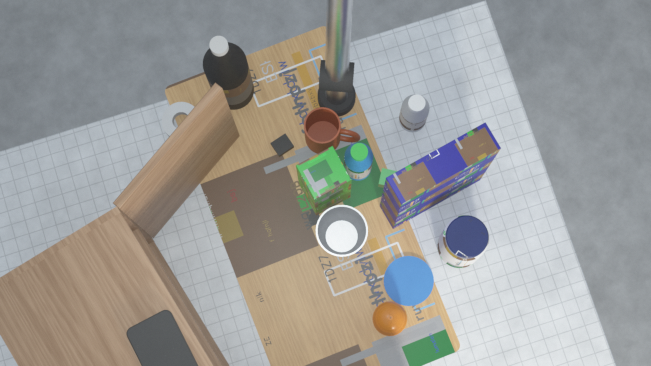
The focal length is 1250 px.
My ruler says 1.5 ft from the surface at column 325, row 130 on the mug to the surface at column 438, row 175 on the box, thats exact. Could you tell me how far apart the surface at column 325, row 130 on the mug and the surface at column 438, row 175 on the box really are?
1.5 ft
